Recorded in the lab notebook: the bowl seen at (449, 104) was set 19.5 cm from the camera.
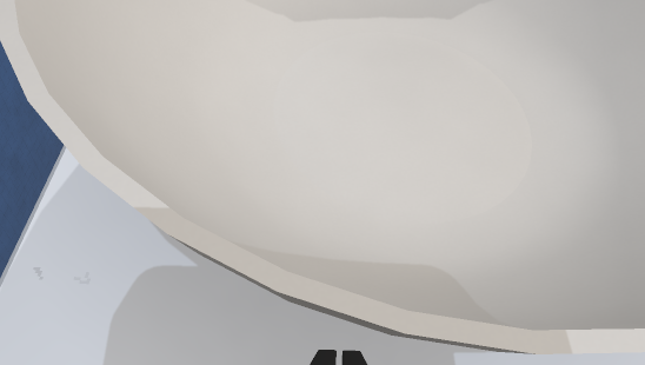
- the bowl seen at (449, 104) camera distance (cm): 19.5
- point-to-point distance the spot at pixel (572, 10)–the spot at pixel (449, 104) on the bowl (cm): 6.3
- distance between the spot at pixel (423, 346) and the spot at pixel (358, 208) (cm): 4.3
